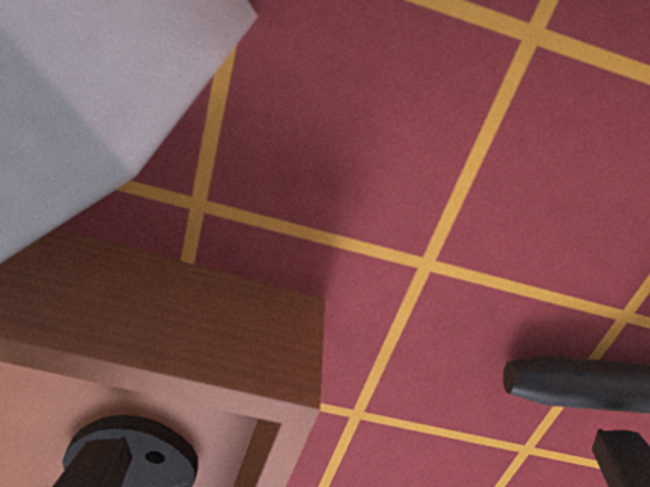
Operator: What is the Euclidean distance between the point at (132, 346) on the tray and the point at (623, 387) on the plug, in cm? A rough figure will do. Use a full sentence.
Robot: The Euclidean distance from the point at (132, 346) on the tray to the point at (623, 387) on the plug measures 8 centimetres.
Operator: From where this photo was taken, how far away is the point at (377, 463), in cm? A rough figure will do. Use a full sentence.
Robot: The distance between the lens and the point at (377, 463) is 12 centimetres.
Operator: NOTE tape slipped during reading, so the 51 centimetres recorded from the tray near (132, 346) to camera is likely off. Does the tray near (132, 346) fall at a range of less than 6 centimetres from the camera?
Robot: Nope.
